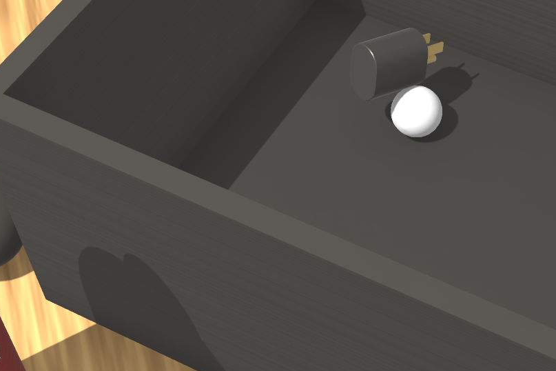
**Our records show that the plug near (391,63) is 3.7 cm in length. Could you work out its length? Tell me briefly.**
3.7 cm.

